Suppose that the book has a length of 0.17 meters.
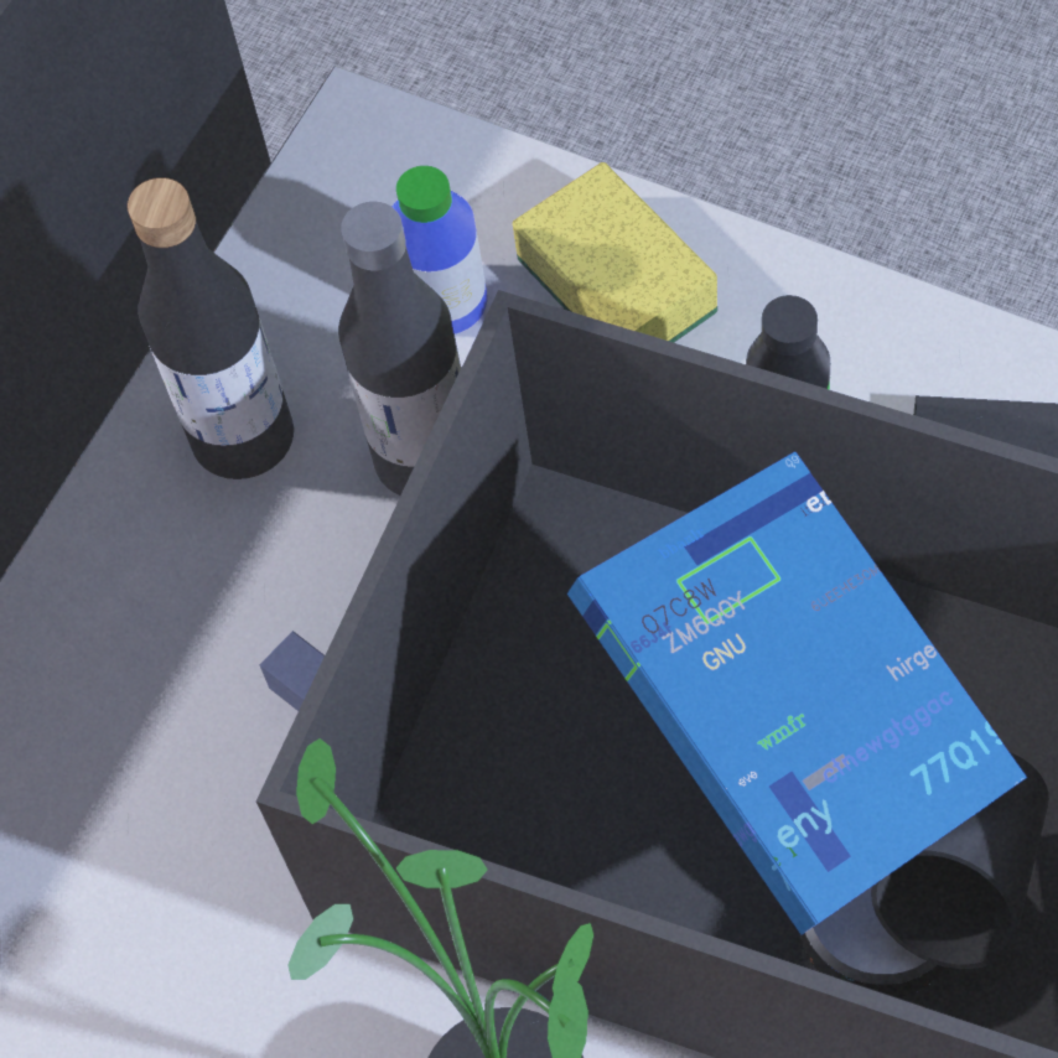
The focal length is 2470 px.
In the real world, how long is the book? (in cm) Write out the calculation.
Actual size = 17.0 cm (as stated)
So the length is 17.0 cm.
